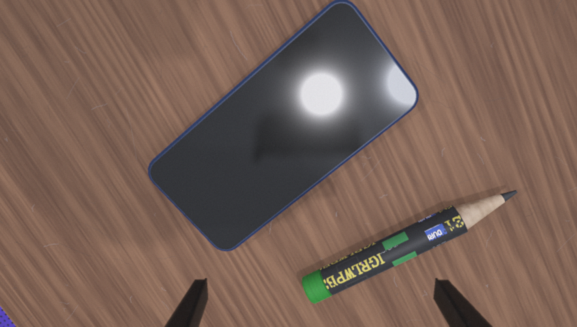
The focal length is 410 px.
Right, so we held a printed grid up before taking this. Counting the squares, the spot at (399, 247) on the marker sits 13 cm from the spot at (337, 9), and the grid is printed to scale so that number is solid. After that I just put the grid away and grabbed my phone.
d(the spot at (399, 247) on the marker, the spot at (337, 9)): 13 cm.
